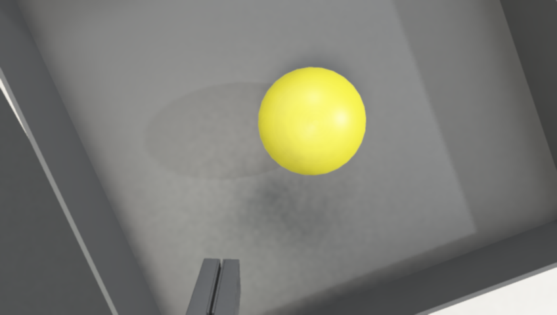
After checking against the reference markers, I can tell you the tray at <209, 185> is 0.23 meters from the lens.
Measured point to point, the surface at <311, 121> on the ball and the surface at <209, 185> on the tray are 0.09 meters apart.
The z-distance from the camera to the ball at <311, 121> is 0.169 meters.
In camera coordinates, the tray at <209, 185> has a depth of 0.23 meters.
